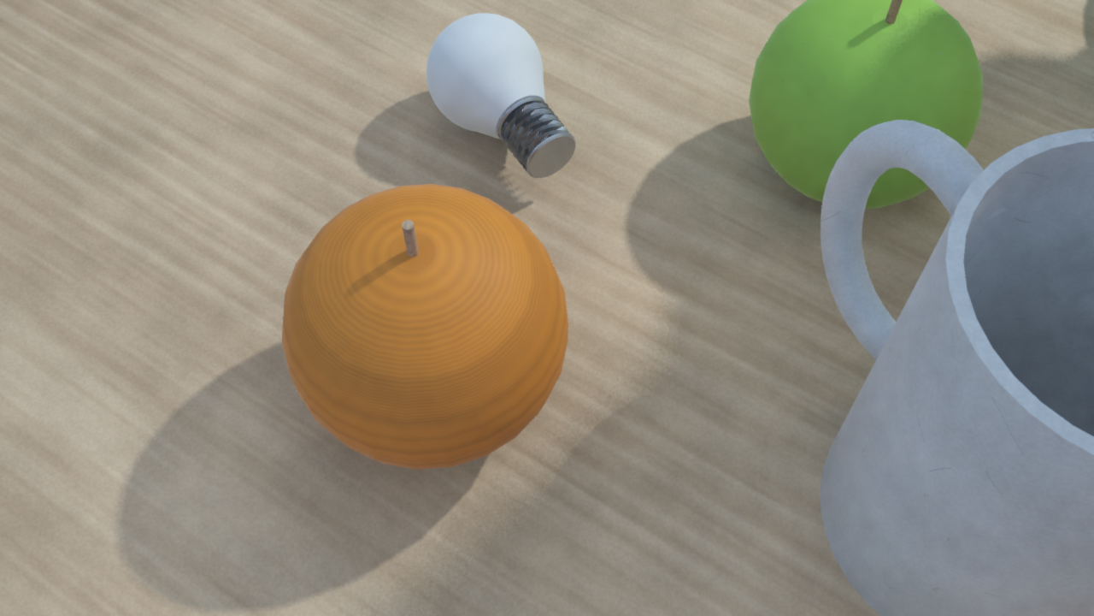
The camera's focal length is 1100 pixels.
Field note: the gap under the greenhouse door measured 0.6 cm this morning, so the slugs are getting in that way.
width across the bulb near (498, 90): 3 cm
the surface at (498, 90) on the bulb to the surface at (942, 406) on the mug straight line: 16.3 cm
